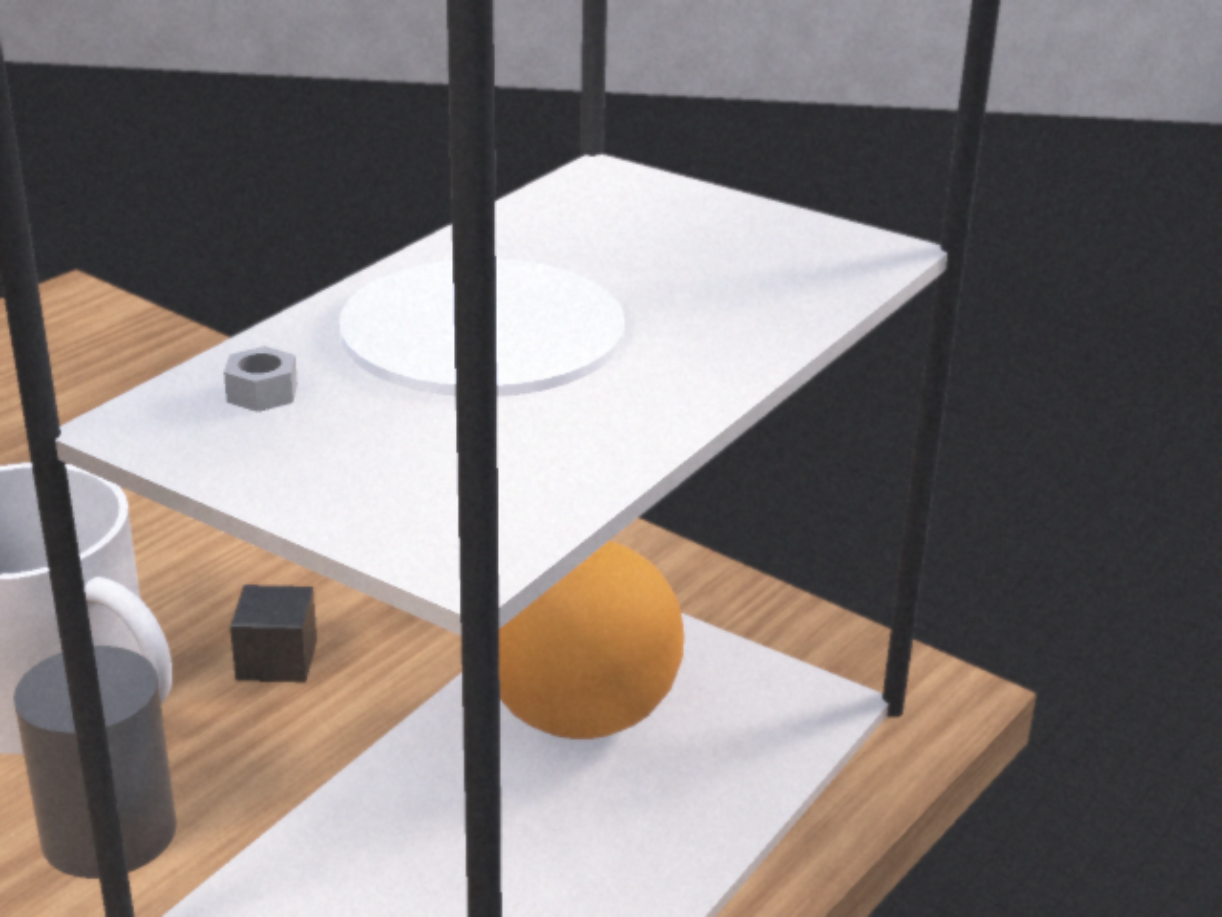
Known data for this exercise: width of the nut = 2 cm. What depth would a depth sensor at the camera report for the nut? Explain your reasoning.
Physical size = 2.0 cm (given)
Edge pixels: (226, 382), (295, 376)
Size in pixels = √((295 - 226)² + (382 - 376)²) = 69 px
Focal length ≈ 1790 px
Distance = focal length × physical size / size in pixels = 1790 × 2.0 / 69 = 51.9 cm
